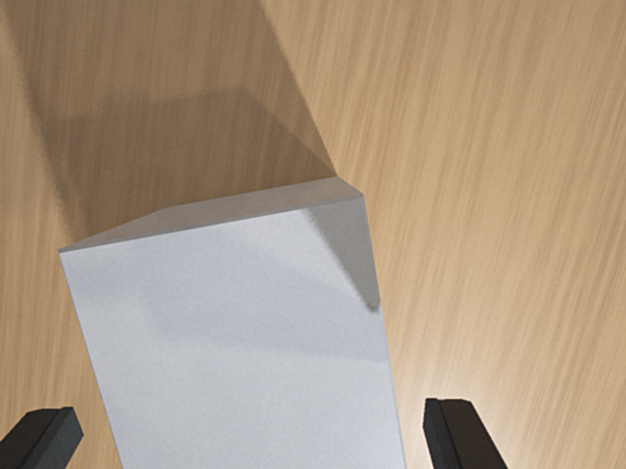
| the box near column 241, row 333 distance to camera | 10 cm |
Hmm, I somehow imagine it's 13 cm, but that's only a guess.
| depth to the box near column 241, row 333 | 10 cm |
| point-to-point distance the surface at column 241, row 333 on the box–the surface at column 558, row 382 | 16 cm |
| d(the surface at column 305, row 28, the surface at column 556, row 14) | 10 cm |
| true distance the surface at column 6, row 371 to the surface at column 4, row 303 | 3 cm |
